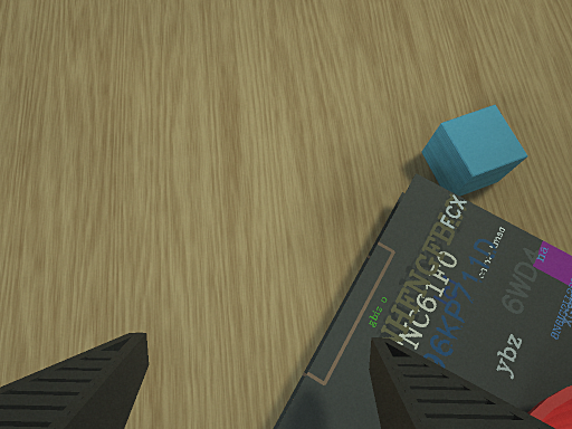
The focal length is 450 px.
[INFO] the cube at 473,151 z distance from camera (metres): 0.175
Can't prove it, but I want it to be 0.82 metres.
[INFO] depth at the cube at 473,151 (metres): 0.175
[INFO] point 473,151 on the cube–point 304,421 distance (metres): 0.118
